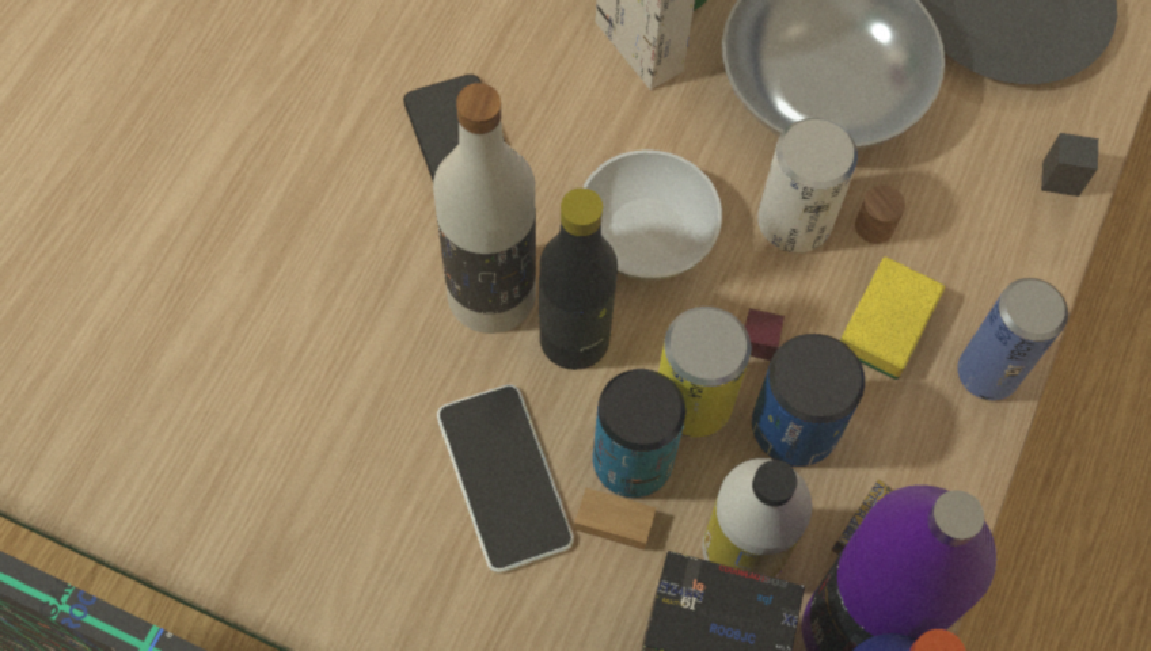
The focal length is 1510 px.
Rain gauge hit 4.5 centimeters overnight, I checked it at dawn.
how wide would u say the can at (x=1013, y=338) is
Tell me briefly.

Looks like 5.1 centimeters.

